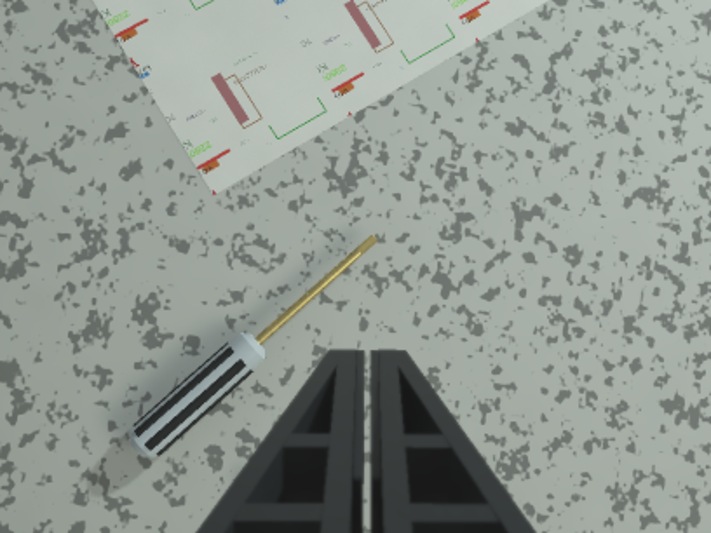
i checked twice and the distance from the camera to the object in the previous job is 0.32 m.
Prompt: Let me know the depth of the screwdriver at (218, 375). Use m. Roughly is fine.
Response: 0.32

